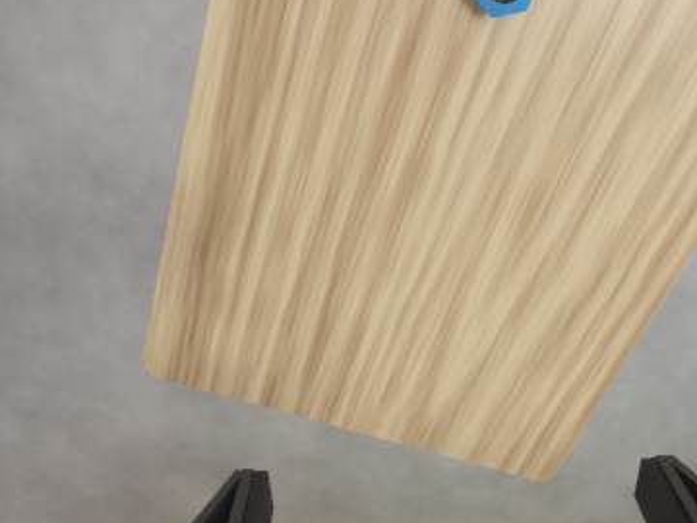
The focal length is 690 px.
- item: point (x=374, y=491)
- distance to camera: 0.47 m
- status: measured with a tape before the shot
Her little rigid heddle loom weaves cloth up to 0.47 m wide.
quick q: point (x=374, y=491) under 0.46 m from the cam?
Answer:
no
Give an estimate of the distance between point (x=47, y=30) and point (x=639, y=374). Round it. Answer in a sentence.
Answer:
It comes to 0.37 m.
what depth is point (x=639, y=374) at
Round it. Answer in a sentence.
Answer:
The depth is 0.41 m.
